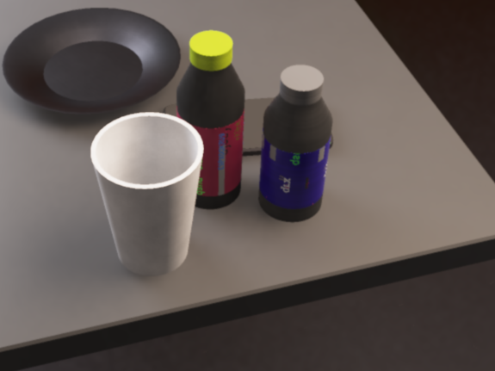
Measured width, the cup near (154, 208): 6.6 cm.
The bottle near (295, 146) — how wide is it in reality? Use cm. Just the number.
4.9
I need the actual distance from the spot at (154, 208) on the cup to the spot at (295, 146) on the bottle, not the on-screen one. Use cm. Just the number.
11.7
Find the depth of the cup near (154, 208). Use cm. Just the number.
57.5
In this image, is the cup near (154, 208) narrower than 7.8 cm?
Yep
